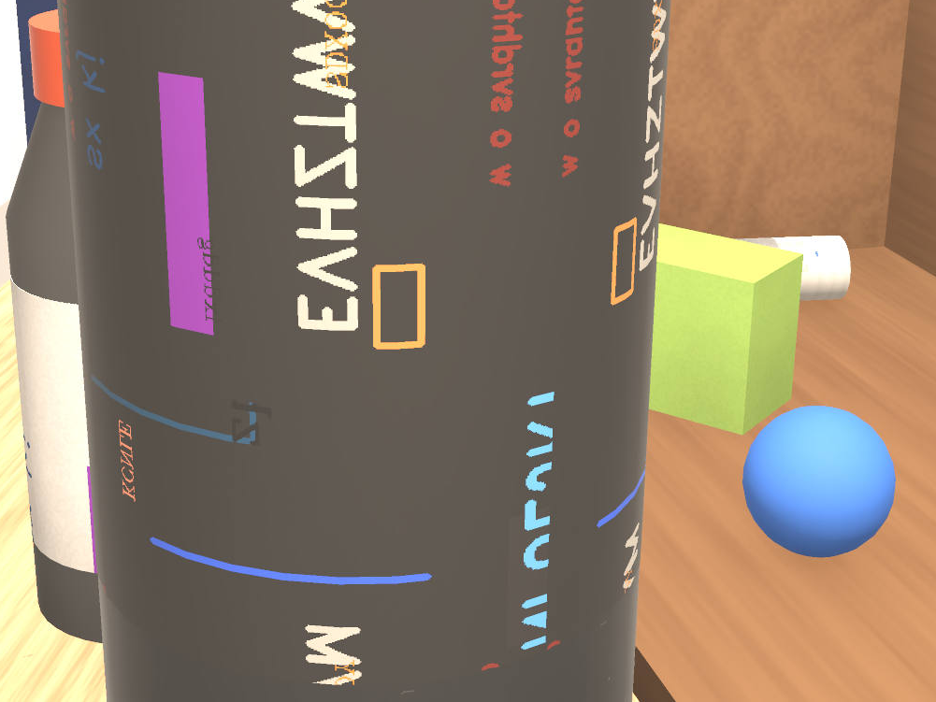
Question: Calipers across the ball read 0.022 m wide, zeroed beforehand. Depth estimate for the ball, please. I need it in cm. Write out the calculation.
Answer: True size ≈ 2.2 cm (given)
Edges: (742, 481), (895, 481)
Apparent size = 895 − 742 = 153 px
Focal length ≈ 1640 px
Distance = focal length × true size ÷ apparent size = 1640 × 2.2 ÷ 153 = 23.6 cm
